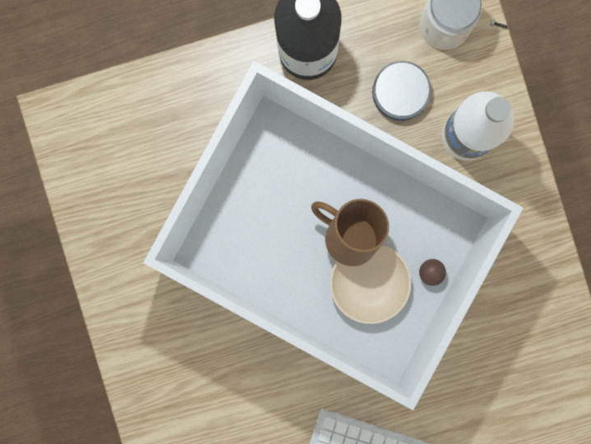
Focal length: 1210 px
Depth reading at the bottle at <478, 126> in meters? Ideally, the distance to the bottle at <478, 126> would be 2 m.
About 1.58 m.

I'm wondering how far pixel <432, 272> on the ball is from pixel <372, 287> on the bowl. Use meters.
I get 0.1 m.

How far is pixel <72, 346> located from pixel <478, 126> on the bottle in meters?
It comes to 1.42 m.

